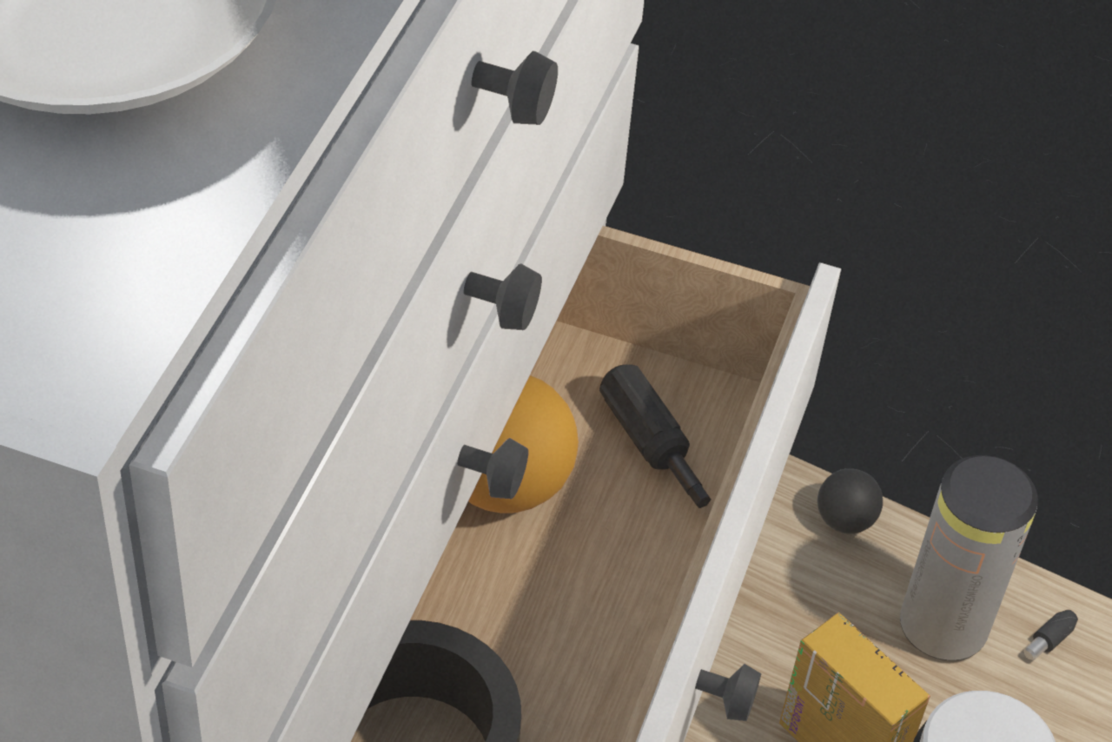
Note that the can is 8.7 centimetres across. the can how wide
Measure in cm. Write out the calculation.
Actual size = 8.7 cm (your figure)
No estimate is needed, so the answer is 8.7 cm.
